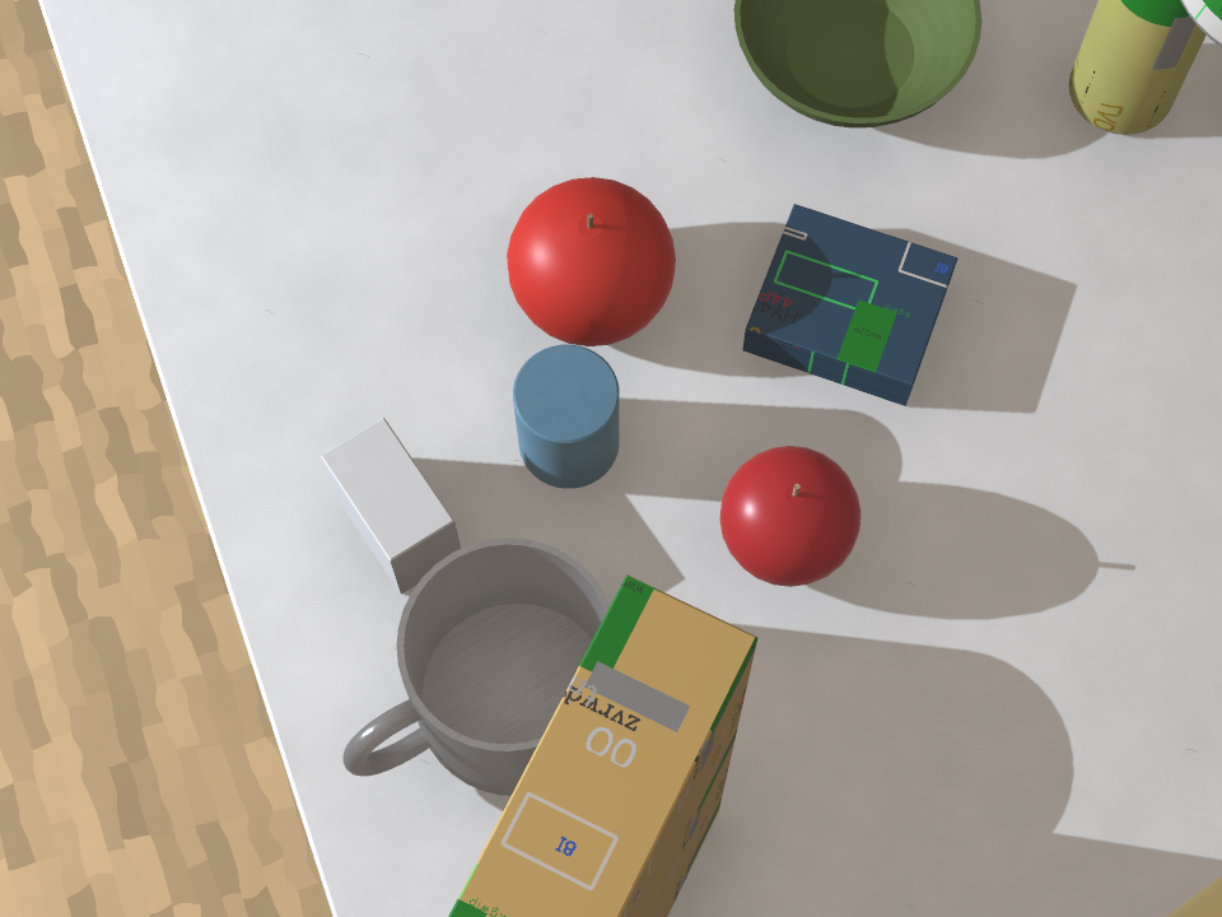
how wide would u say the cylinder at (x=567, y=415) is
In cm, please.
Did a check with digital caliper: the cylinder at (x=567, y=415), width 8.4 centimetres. 8.4cm, as you mentioned.
